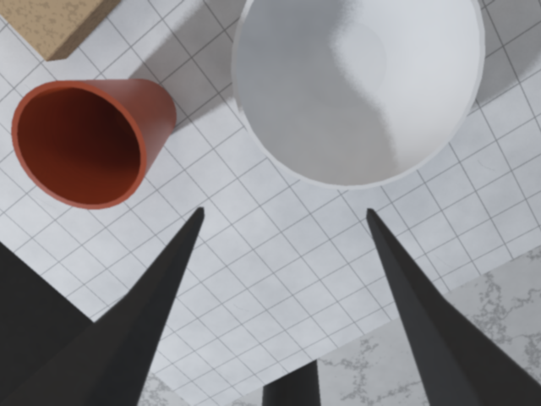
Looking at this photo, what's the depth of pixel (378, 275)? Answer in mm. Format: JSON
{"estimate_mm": 340}
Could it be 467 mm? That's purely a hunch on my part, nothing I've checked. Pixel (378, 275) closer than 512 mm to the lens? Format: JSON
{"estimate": true}
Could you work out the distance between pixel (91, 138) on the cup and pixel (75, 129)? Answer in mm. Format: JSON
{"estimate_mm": 14}
